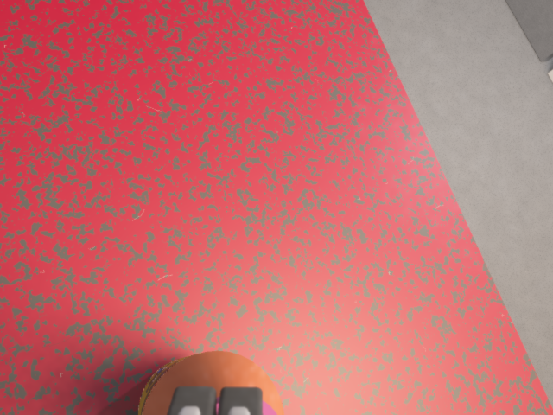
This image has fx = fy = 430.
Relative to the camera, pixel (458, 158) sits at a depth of 55 inches.
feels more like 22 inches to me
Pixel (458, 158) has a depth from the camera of 55 inches.
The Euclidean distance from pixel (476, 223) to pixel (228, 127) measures 46 inches.
